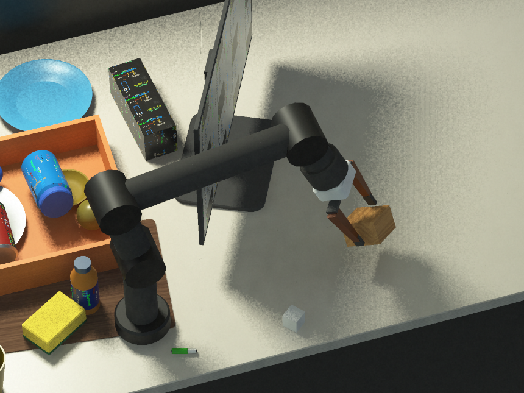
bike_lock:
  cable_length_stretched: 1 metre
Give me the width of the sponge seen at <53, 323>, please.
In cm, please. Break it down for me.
Depth ≈ 514.9 cm
Opposite edges: (40, 308), (67, 337)
Span in pixels = sqrt((67 - 40)^2 + (337 - 308)^2) = 40 px
Focal length ≈ 2920 px
Real span = depth * span in pixels / focal length = 514.9 * 40 / 2920 = 7.1 cm
